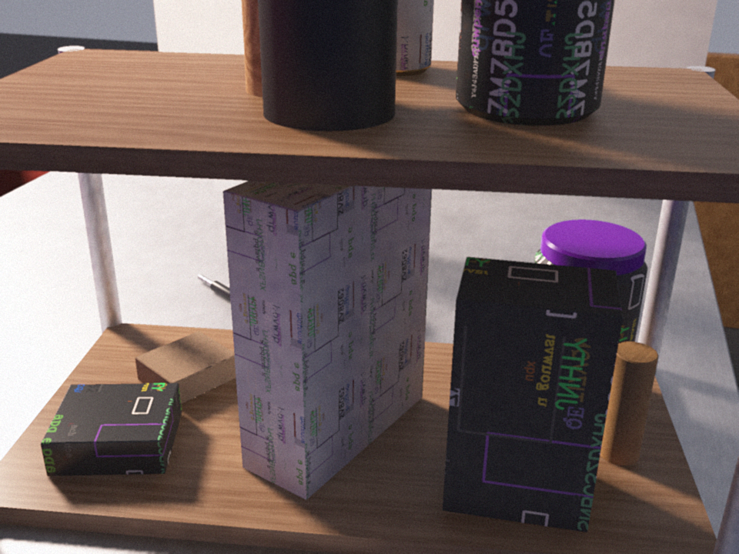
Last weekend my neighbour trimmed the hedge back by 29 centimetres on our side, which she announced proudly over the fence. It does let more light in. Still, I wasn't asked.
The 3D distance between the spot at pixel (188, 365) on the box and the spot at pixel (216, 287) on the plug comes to 20 centimetres.
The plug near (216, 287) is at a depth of 86.3 centimetres.
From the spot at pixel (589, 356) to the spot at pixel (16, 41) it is 585.8 centimetres.
